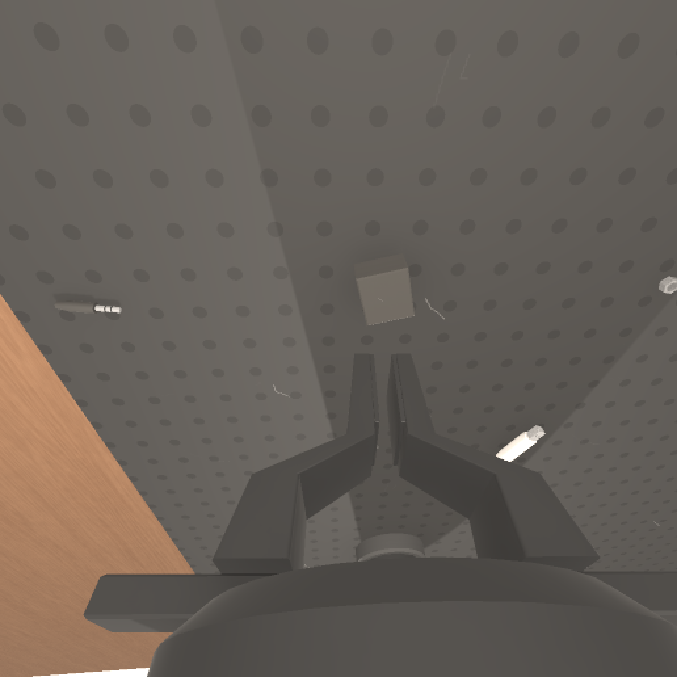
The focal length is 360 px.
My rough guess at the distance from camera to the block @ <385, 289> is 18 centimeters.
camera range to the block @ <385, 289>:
20.2 centimeters
